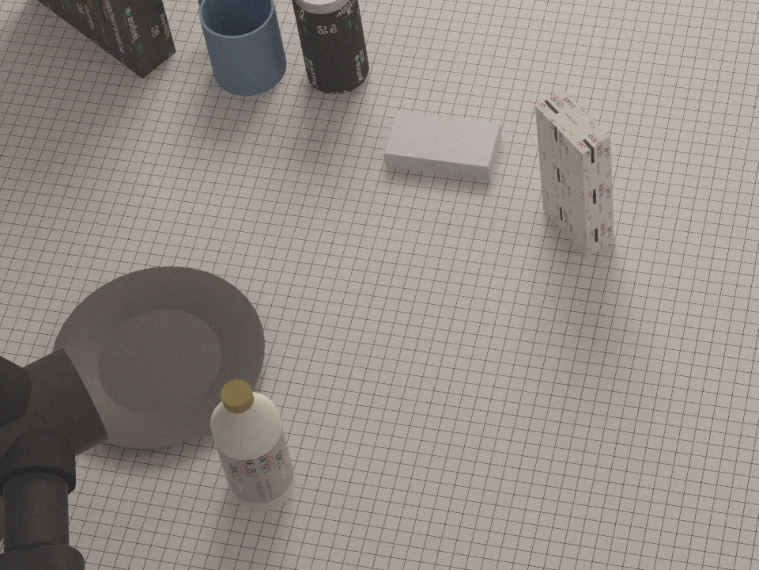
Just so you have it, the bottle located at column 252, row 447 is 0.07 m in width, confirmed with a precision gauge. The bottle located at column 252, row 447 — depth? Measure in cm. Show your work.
Actual size = 7.0 cm (from the question)
Edge pixels: (218, 454), (284, 435)
Apparent size = √((284 - 218)² + (454 - 435)²) = 69 px
Focal length ≈ 2260 px
Distance = focal length × actual size / apparent size = 2260 × 7.0 / 69 = 229.3 cm
